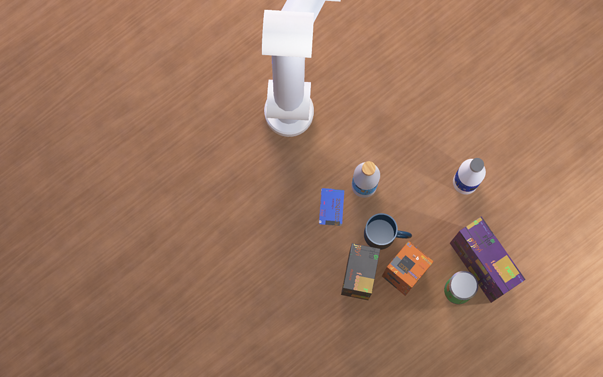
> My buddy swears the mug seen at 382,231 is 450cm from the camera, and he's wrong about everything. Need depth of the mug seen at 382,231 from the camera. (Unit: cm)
roughly 347cm
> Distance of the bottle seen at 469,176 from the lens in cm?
roughly 333cm
